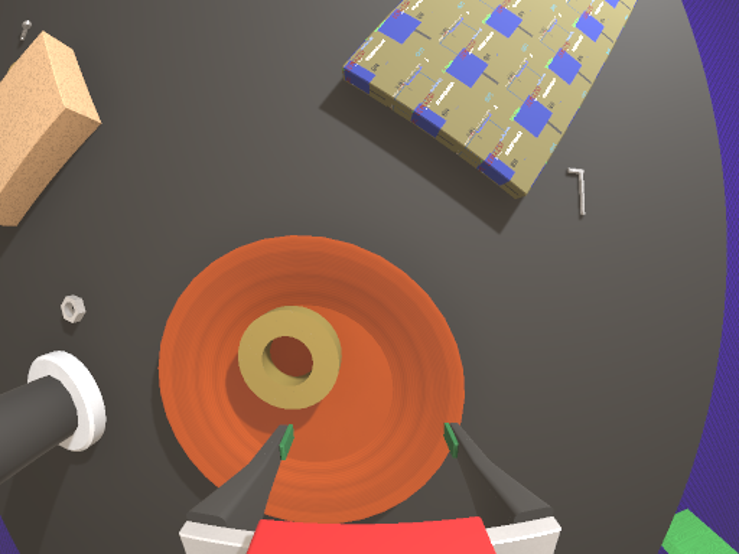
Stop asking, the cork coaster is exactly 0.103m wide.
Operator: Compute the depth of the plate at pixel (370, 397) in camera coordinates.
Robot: 0.241m
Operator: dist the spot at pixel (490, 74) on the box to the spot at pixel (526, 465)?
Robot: 0.282m
